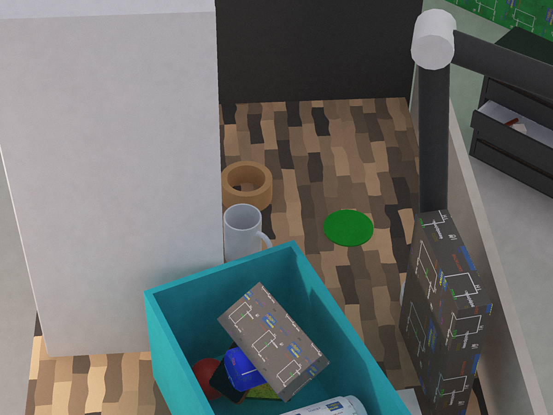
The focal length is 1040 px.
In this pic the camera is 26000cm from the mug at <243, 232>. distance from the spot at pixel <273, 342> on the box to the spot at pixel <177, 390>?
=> Roughly 17cm.
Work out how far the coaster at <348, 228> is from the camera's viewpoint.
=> Roughly 201cm.
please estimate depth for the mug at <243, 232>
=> Roughly 187cm. The 26000cm figure must have the wrong number or unit.
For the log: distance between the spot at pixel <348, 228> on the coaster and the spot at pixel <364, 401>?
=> Roughly 50cm.
